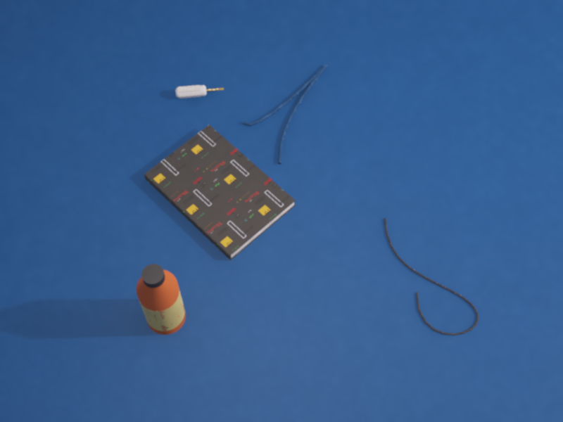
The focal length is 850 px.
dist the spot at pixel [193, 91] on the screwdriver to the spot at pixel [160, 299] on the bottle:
44.1 centimetres
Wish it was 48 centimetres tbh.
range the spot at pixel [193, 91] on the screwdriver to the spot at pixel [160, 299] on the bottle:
44.1 centimetres
